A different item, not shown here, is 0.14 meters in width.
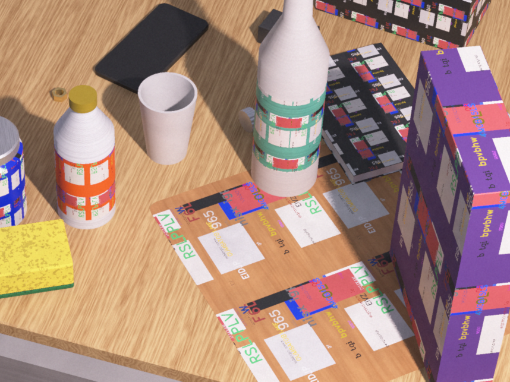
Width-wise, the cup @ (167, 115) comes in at 0.06 meters.
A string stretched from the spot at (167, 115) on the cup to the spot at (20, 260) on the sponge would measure 0.24 meters.
